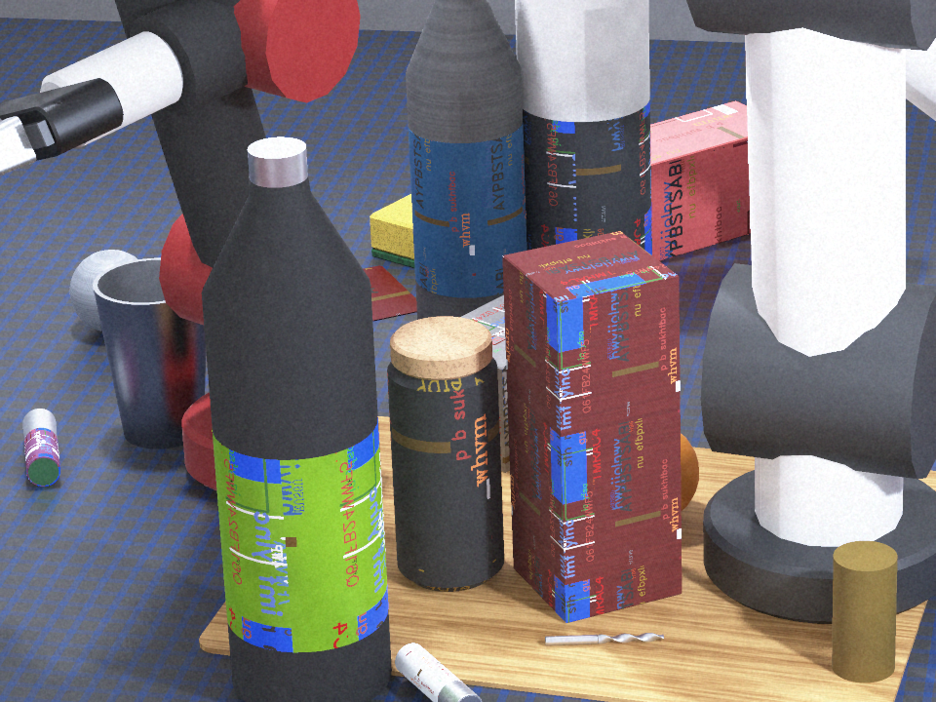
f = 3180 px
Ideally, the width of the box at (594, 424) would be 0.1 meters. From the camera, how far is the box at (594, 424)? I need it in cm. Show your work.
Physical span ≈ 10.0 cm
Edges: (509, 429), (680, 423)
Span in the image = sqrt((680 - 509)^2 + (429 - 423)^2) = 171 px
Distance = focal length * physical span / span in the image = 3180 * 10.0 / 171 = 186.0 cm
